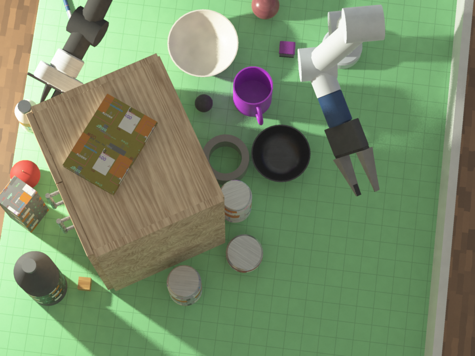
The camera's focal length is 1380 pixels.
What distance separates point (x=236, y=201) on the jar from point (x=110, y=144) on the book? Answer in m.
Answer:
Roughly 0.43 metres.
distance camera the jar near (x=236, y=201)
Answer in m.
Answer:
Roughly 3.06 metres.
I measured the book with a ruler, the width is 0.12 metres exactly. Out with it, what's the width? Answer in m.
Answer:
0.12 metres.
